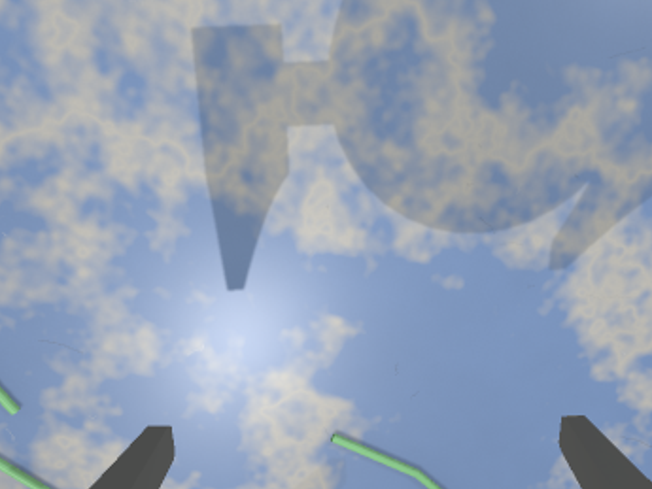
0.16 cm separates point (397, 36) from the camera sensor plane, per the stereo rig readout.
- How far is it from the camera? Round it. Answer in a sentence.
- 0.16 cm can't be right. It looks like about 0.16 m.
